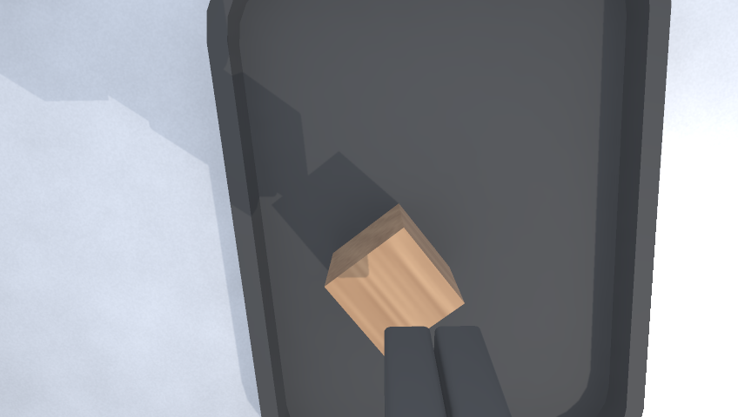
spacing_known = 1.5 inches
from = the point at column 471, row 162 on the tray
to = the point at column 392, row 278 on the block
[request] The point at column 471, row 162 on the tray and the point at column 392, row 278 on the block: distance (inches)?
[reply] 1.5 inches
